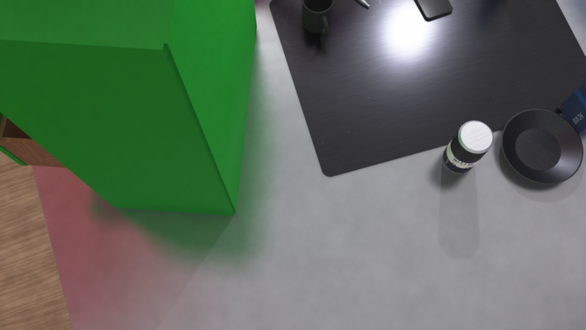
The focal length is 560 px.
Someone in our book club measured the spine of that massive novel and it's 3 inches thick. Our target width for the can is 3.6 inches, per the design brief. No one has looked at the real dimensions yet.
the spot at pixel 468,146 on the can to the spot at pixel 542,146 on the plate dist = 9.1 inches
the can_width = 2.5 inches
